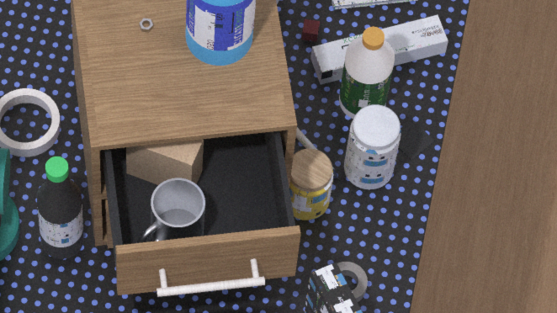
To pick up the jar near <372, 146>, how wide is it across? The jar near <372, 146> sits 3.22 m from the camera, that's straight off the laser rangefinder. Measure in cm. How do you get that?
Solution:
Distance = 322.0 cm (from the question)
Edges: (347, 142), (396, 151)
Apparent span = sqrt((396 - 347)^2 + (151 - 142)^2) = 50 px
Focal length ≈ 2360 px
Actual span = distance * apparent span / focal length = 322.0 * 50 / 2360 = 6.8 cm
